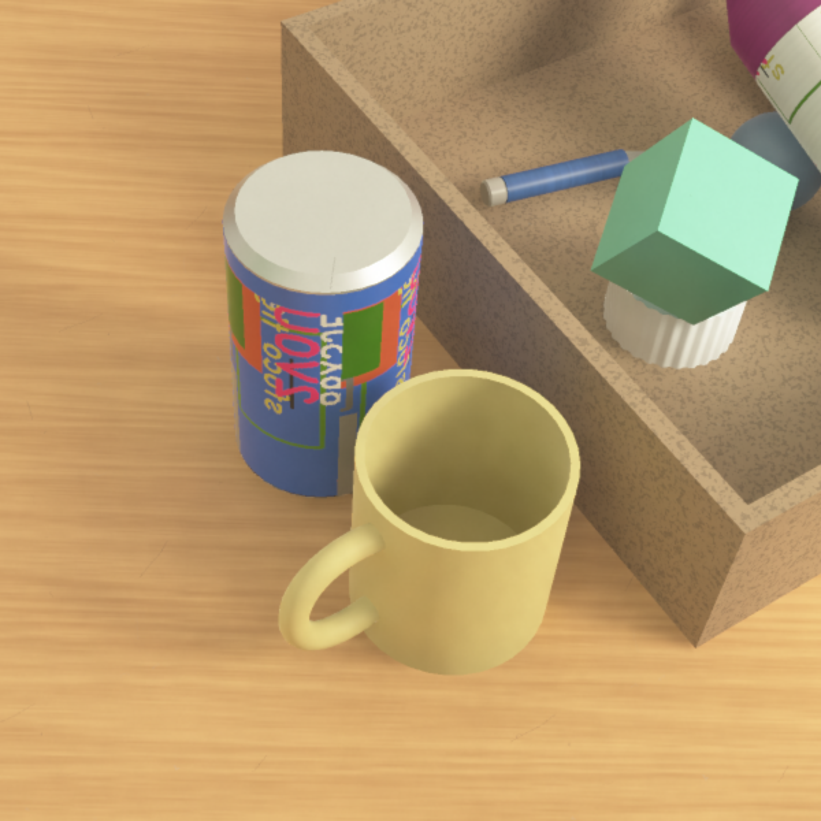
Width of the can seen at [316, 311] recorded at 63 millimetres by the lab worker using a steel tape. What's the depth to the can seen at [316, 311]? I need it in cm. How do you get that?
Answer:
Actual span = 6.3 cm (your figure)
Endpoints: (229, 324), (413, 324)
Span in the image = 413 - 229 = 184 px
Focal length ≈ 1440 px
Distance from the camera = focal length * actual span / span in the image = 1440 * 6.3 / 184 = 49.3 cm
